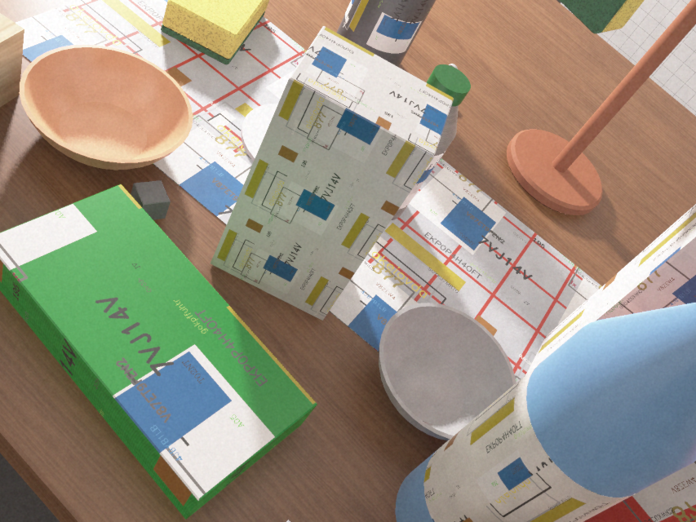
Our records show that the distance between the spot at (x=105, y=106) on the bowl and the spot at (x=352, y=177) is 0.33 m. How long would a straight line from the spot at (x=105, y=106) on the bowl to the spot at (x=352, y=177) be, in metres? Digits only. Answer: 0.33
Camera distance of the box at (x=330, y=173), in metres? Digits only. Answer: 0.591
